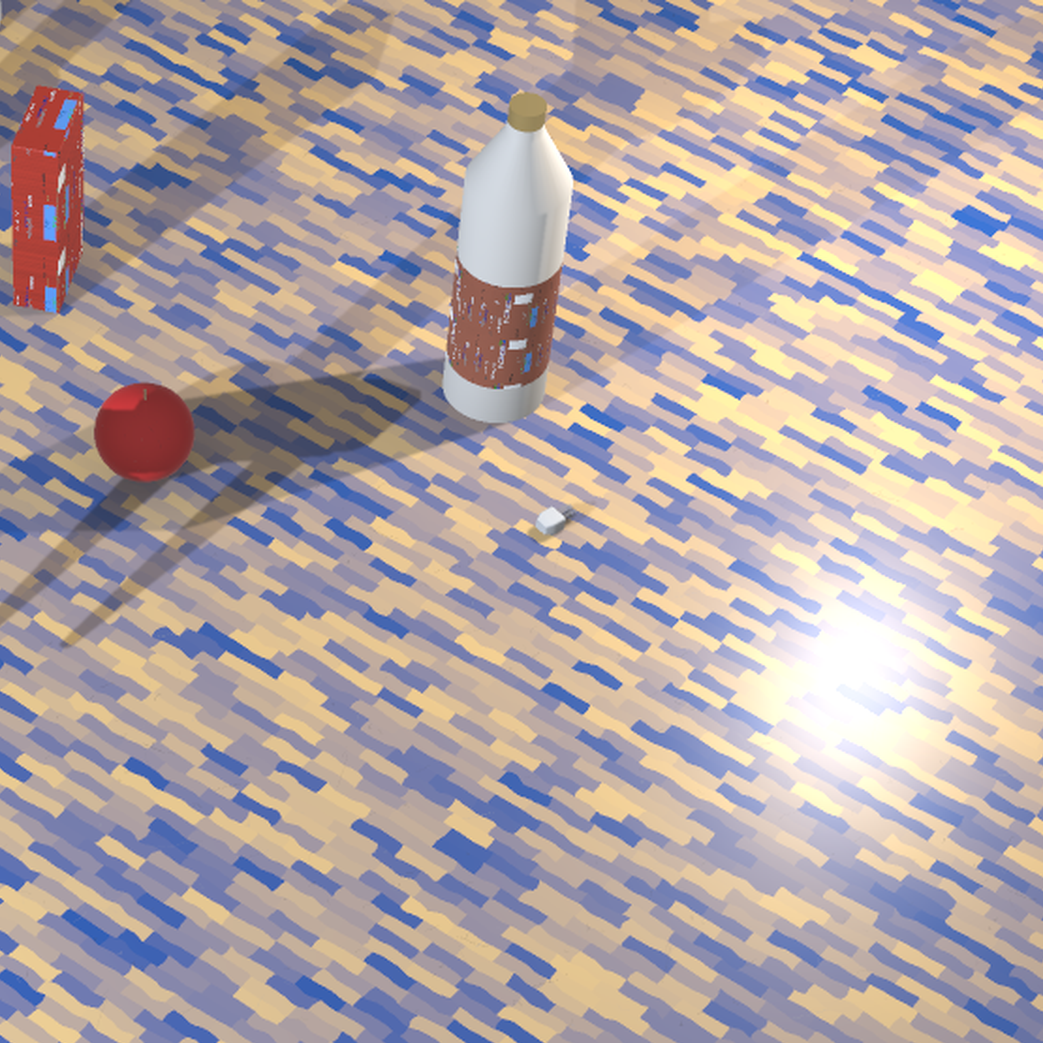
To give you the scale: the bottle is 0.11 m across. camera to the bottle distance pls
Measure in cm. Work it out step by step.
True size ≈ 11.0 cm (your figure)
Edge pixels: (458, 252), (561, 263)
Size in the image = √((561 − 458)² + (263 − 252)²) = 104 px
Focal length ≈ 3670 px
Distance from the camera = focal length × true size ÷ size in the image = 3670 × 11.0 ÷ 104 = 388.2 cm
